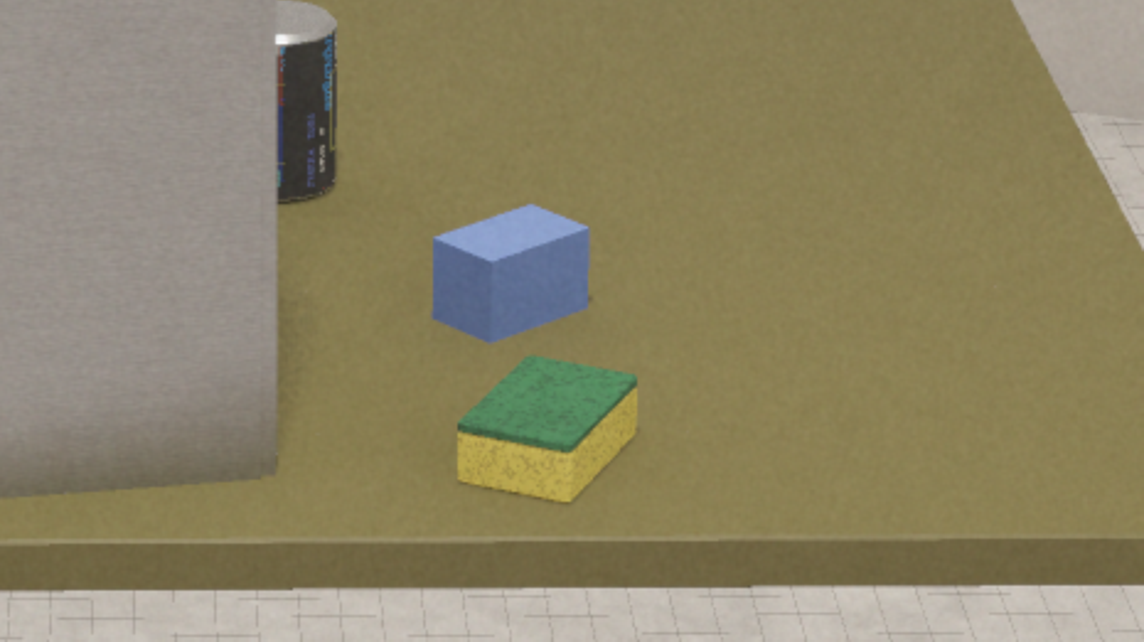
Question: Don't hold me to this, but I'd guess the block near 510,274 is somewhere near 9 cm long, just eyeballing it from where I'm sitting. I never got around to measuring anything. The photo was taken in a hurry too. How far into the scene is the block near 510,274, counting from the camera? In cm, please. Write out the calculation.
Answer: Actual span ~ 9.4 cm
Edge pixels: (433, 300), (587, 248)
Apparent span = sqrt((587 - 433)**2 + (300 - 248)**2) = 163 px
Focal length ~ 4630 px
Depth = focal length * actual span / apparent span = 4630 * 9.4 / 163 = 267.0 cm
